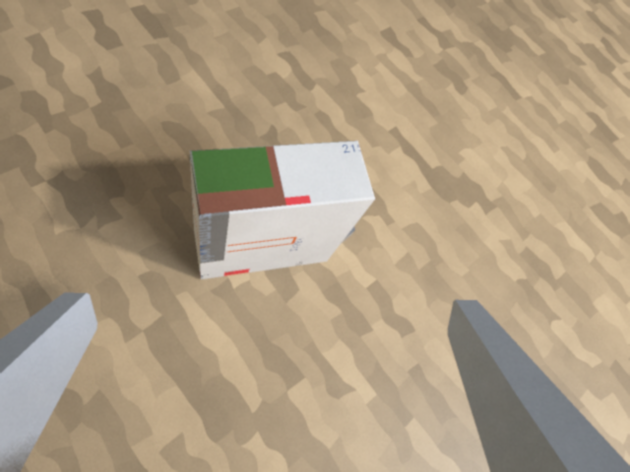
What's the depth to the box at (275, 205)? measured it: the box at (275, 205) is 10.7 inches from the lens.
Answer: 10.7 inches
